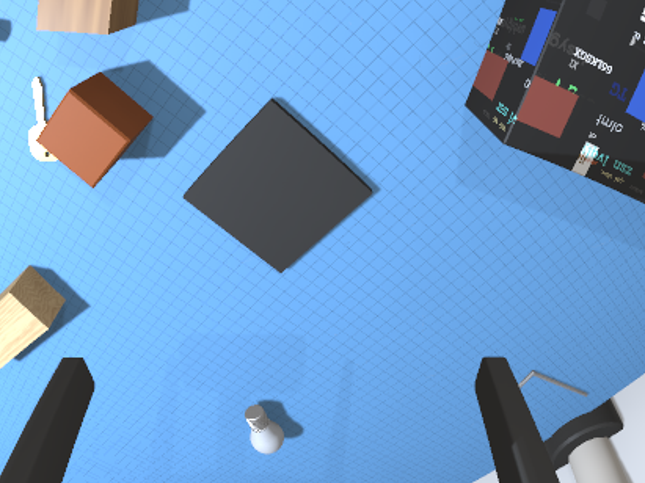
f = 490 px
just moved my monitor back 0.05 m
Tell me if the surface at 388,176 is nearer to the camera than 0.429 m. yes
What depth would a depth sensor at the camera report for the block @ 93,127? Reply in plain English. About 0.223 m.
